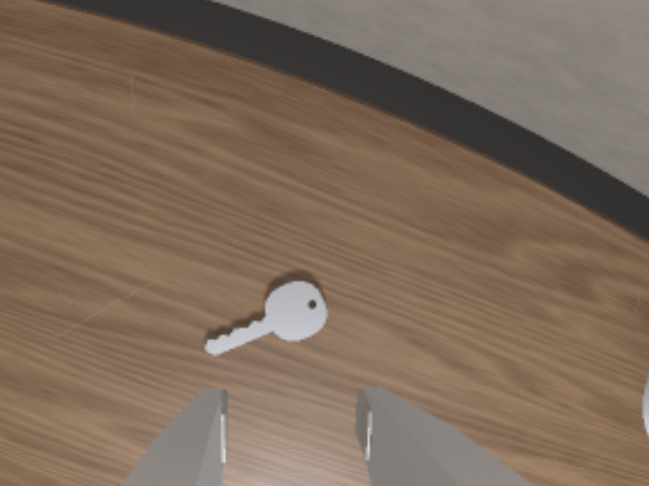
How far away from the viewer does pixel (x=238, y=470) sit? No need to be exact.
27 centimetres
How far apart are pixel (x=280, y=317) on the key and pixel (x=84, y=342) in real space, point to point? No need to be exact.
9 centimetres
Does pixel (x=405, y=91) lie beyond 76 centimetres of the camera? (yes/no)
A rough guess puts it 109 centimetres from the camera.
yes
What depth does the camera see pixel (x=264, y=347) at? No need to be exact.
26 centimetres
